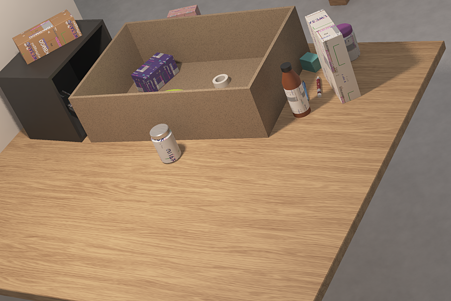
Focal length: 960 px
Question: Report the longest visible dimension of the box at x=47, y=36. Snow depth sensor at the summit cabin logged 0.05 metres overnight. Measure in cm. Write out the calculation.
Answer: Depth ≈ 290.5 cm
Edges: (19, 51), (75, 21)
Apparent size = √((75 - 19)² + (51 - 21)²) = 64 px
True size = depth × apparent size / focal length = 290.5 × 64 / 960 = 19.4 cm
